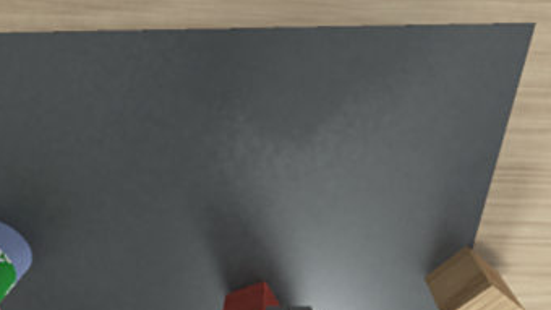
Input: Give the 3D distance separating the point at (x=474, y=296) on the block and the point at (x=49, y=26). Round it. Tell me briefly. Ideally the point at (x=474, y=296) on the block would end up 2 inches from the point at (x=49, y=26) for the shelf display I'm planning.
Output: Just about 9 inches.
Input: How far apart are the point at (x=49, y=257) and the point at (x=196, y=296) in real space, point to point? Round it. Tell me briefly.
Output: Looks like 3 inches.
